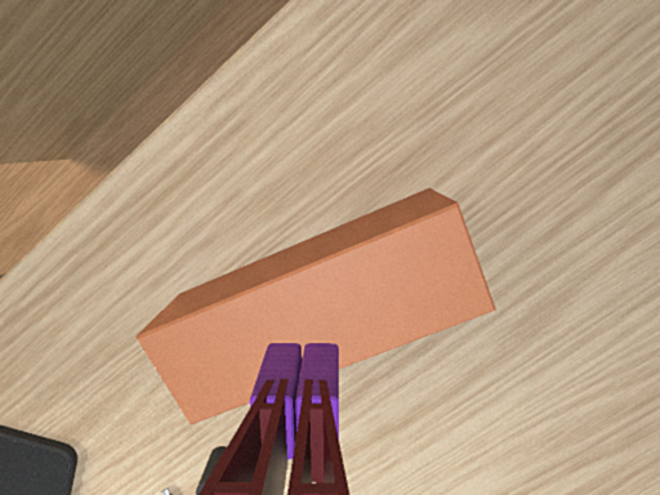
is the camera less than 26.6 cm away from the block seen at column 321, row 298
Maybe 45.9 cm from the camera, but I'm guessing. yes
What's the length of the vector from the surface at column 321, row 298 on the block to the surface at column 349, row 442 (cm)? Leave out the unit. 13
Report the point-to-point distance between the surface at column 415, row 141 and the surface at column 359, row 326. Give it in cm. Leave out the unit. 9.6
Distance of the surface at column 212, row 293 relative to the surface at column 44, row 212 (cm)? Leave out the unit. 114
